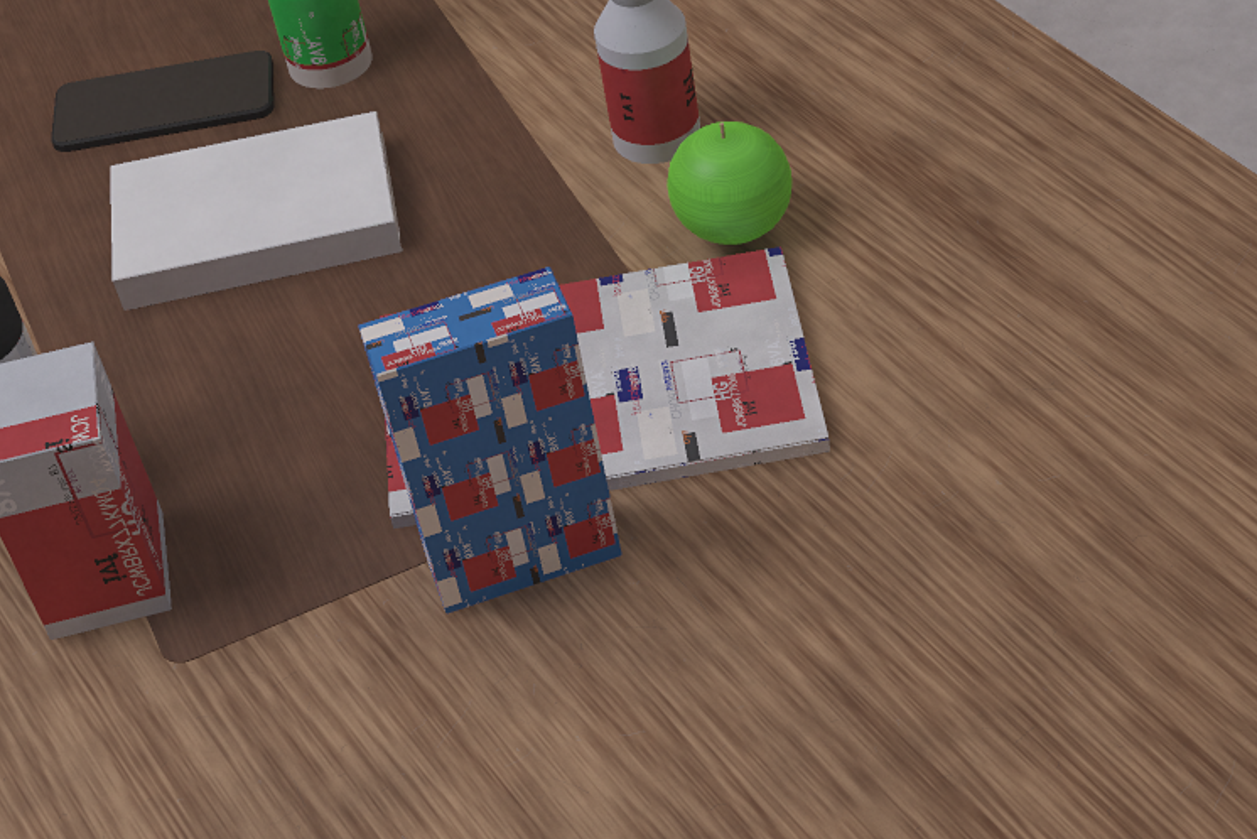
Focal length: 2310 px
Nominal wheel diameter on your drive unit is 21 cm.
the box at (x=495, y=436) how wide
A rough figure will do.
10 cm
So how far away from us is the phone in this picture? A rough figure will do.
153 cm
